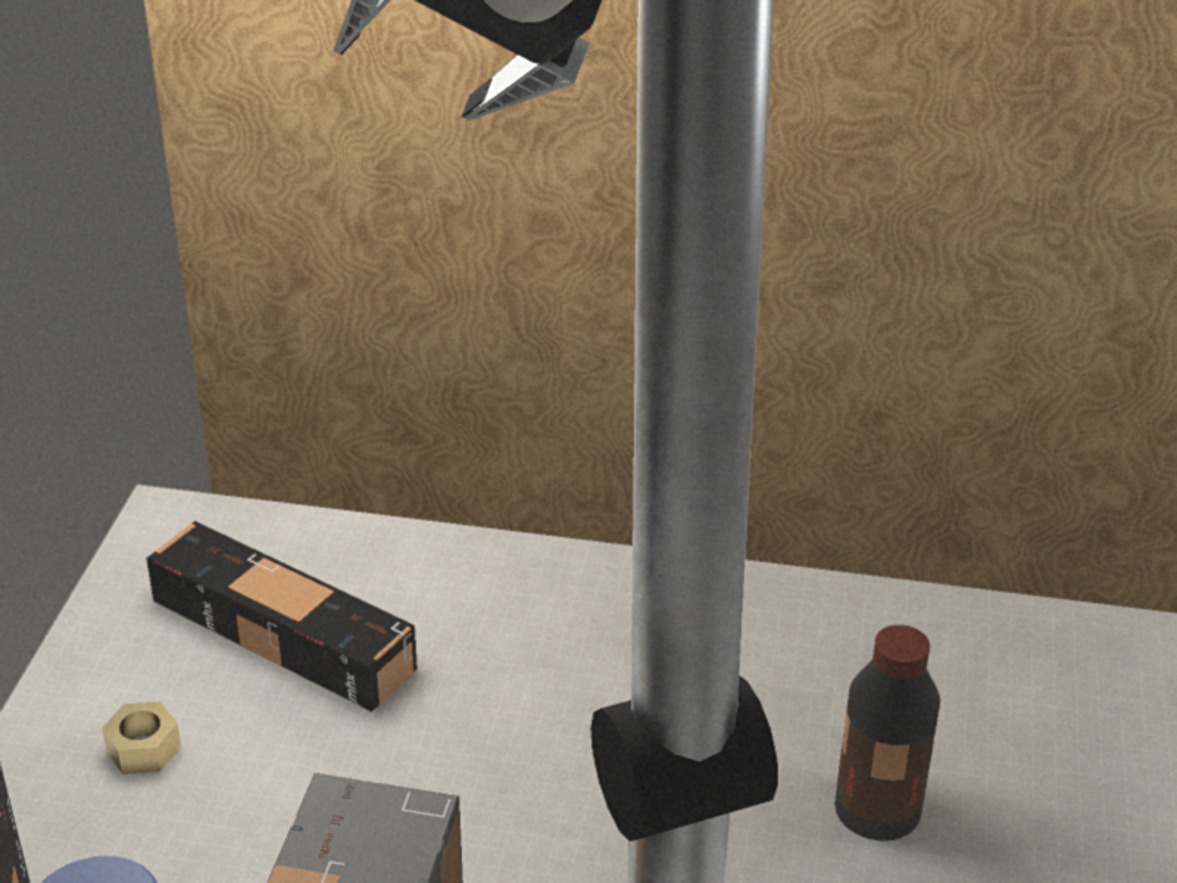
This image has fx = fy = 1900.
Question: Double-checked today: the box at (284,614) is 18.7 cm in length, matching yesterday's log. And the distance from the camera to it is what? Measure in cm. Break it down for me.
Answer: True size = 18.7 cm, as given
Edge pixels: (158, 550), (409, 676)
Size in pixels = √((409 - 158)² + (676 - 550)²) = 281 px
Depth = focal length × true size / size in pixels = 1900 × 18.7 / 281 = 126.4 cm
